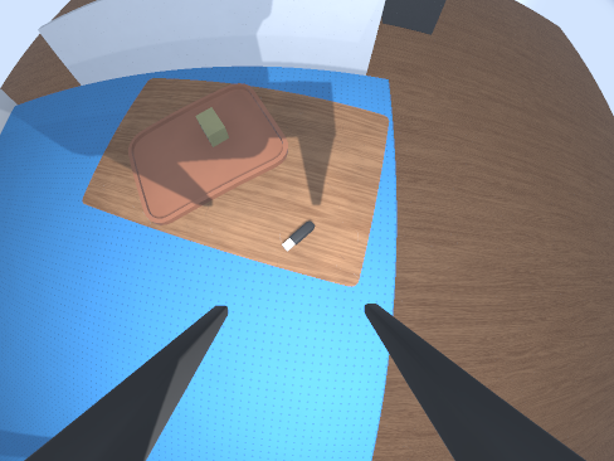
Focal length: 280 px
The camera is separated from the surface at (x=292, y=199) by 16.4 inches.
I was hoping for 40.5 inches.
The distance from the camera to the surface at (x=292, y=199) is 16.4 inches.
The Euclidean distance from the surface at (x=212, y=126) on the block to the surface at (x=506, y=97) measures 96.5 inches.
